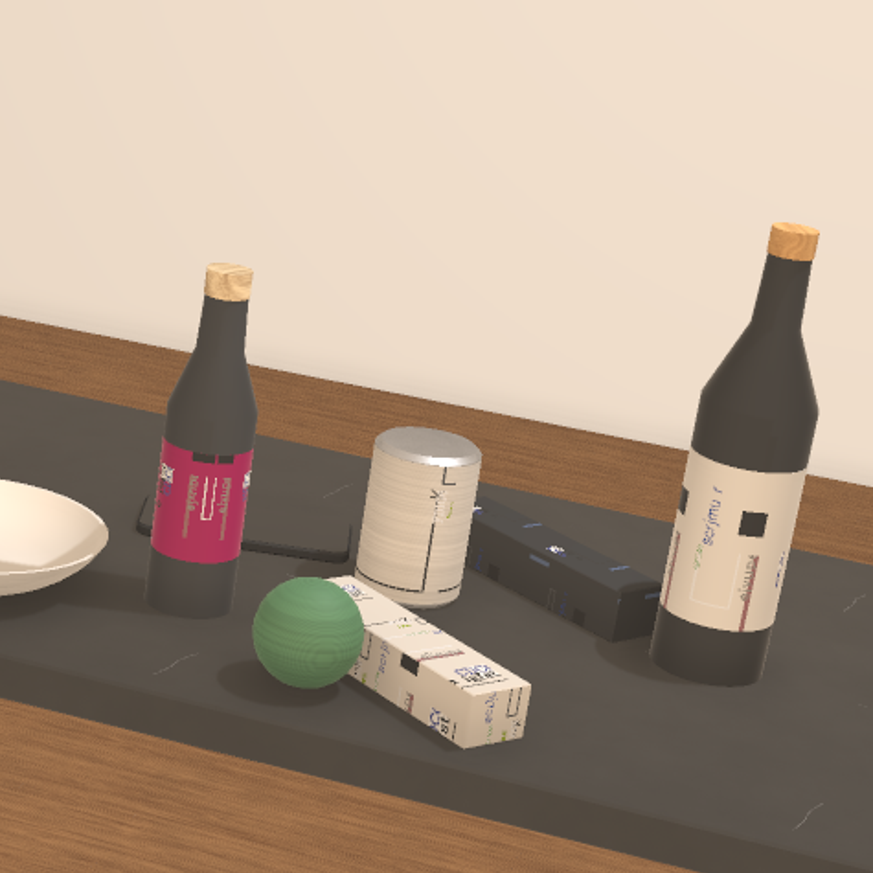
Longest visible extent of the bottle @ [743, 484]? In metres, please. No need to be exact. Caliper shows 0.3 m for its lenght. 0.3 m
